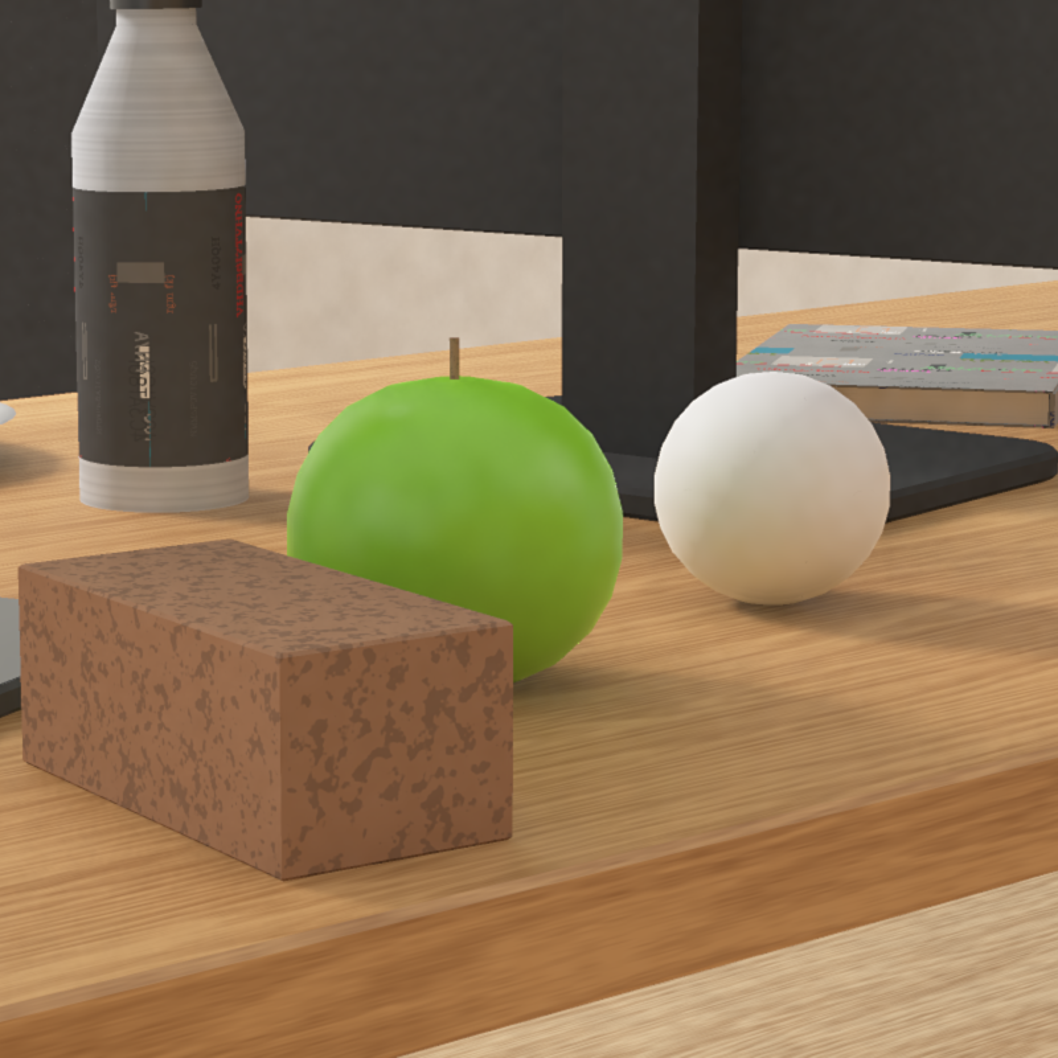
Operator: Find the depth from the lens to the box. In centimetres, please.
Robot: 64 cm.
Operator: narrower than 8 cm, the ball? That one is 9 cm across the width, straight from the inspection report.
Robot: No.
